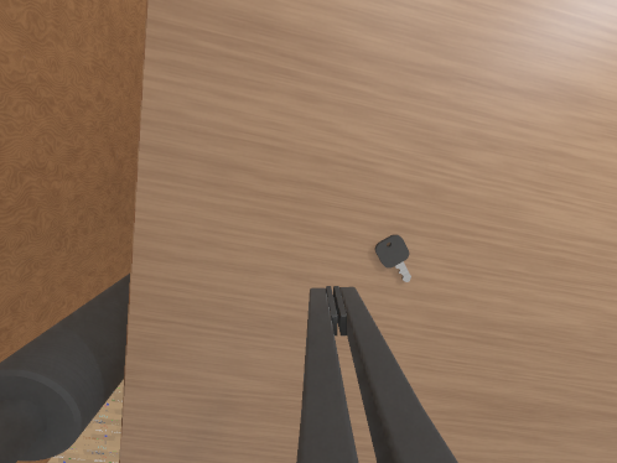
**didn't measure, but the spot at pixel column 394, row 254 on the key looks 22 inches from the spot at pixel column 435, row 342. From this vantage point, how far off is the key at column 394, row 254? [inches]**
The key at column 394, row 254 has a depth from the camera of 9 inches.

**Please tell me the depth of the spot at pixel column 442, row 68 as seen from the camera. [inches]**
The camera sees the spot at pixel column 442, row 68 at a depth of 8 inches.

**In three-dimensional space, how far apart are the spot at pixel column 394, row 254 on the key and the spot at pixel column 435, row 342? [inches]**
The segment joining the spot at pixel column 394, row 254 on the key and the spot at pixel column 435, row 342 has a length of 3.8 inches.

